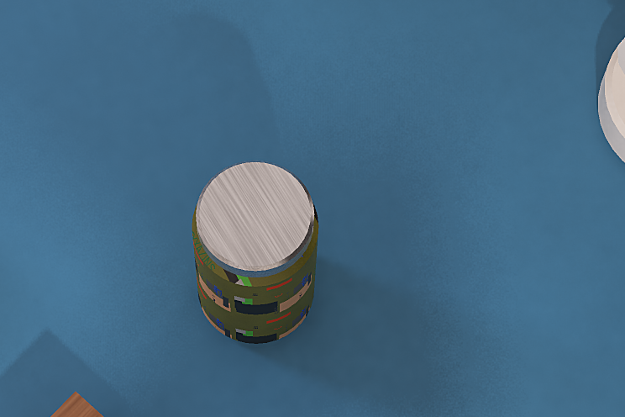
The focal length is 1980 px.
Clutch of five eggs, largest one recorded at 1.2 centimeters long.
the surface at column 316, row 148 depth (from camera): 125.8 centimeters
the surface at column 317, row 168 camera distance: 125.3 centimeters
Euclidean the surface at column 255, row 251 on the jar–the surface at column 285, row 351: 13.5 centimeters
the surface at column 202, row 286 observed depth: 115.7 centimeters
